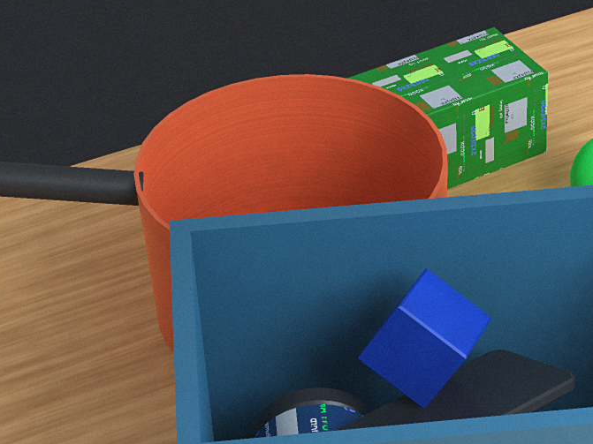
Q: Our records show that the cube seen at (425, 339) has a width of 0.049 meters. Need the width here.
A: 0.049 meters
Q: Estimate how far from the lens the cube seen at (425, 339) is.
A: Approximately 1.188 meters
